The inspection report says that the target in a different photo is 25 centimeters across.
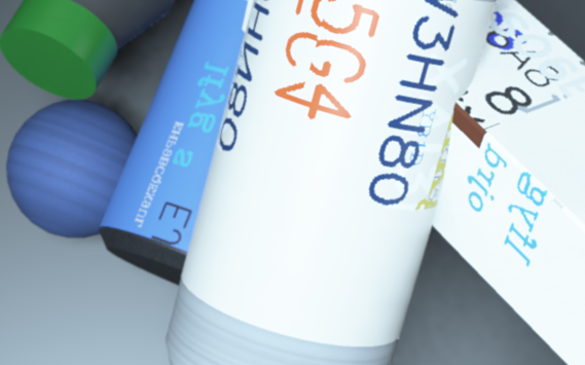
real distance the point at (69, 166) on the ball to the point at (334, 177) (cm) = 14
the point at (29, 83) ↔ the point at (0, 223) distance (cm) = 5
